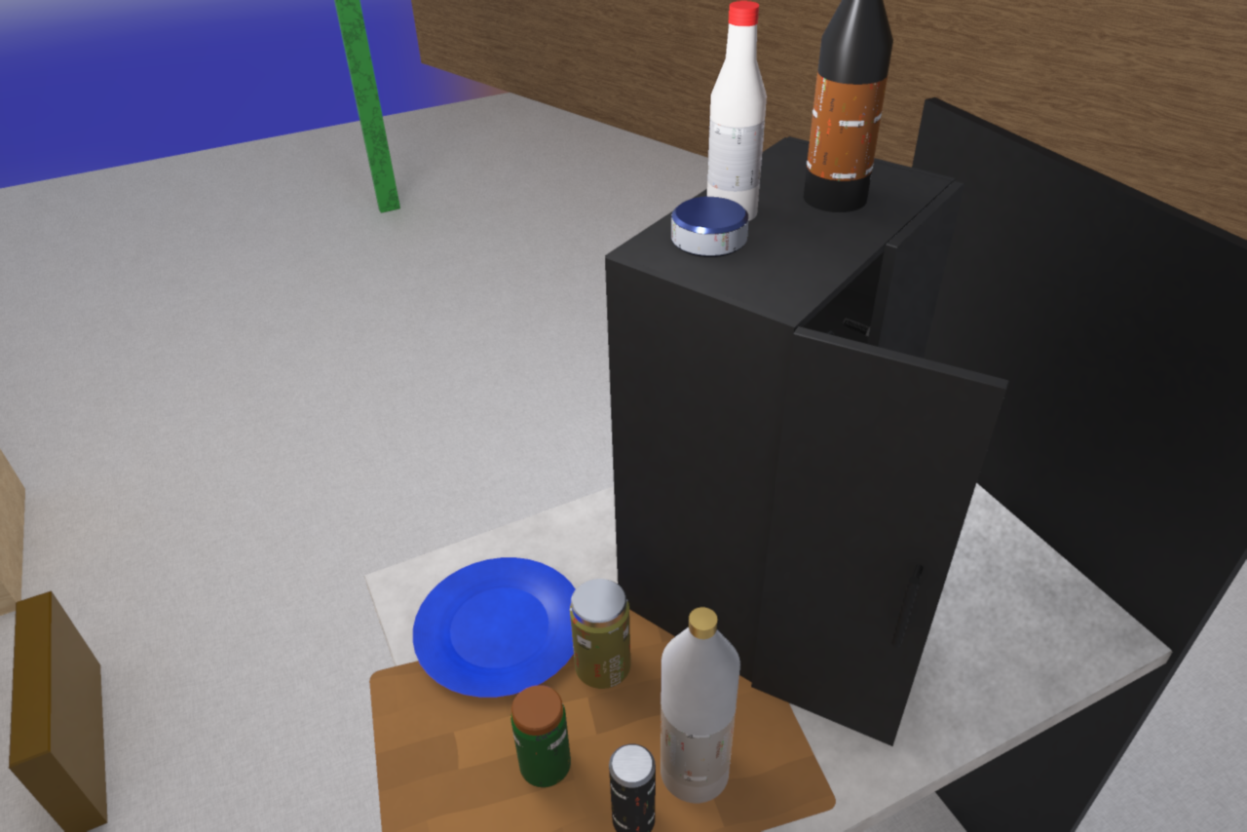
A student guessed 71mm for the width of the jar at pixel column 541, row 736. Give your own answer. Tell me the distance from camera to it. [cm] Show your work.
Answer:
Real size ≈ 6.3 cm
Opposite edges: (515, 739), (567, 732)
Size in pixels = √((567 − 515)² + (739 − 732)²) = 52 px
Focal length ≈ 890 px
Distance from the camera = focal length × real size ÷ size in pixels = 890 × 6.3 ÷ 52 = 107.8 cm
